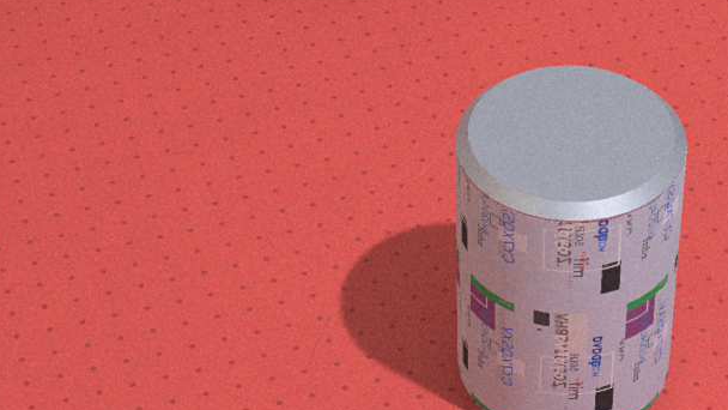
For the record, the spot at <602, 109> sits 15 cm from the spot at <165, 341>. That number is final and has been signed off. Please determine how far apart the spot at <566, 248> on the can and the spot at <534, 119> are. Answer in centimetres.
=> ~3.7 cm
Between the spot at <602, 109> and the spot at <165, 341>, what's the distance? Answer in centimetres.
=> 15 cm
